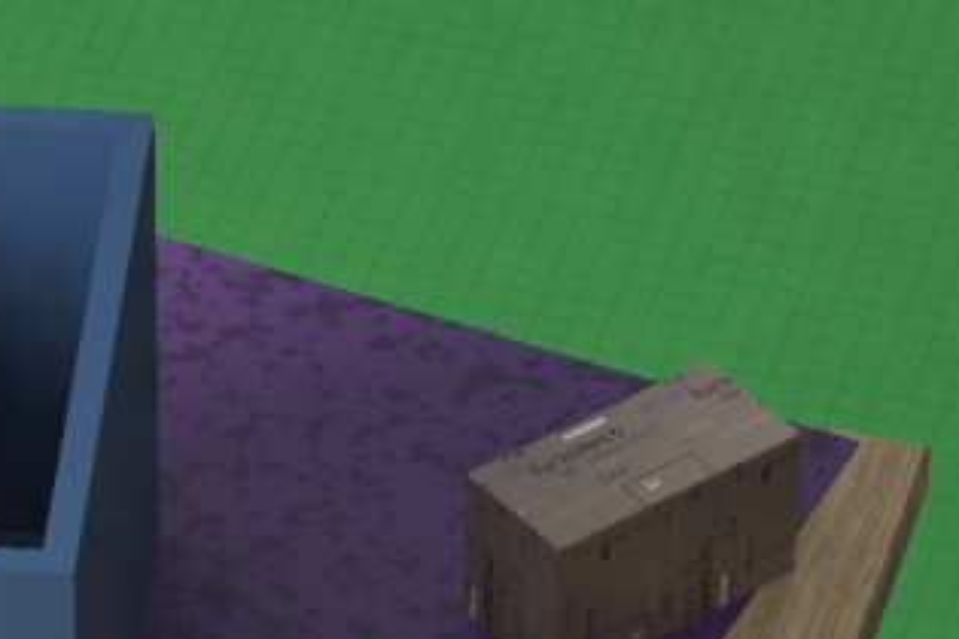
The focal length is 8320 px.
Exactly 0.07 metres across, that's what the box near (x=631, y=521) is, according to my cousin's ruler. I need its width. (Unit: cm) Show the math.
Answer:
Real span = 7.0 cm (from the question)
So the width is 7.0 cm.
